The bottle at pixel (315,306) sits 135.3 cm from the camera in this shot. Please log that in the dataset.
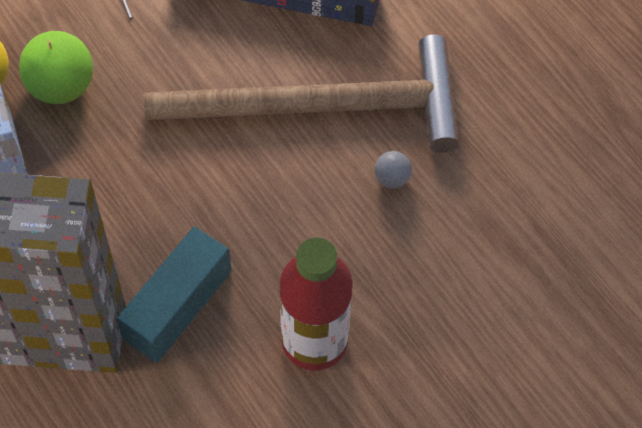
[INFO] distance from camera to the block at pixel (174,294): 146.5 cm
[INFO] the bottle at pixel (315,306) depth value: 135.3 cm
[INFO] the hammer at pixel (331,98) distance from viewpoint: 162.1 cm
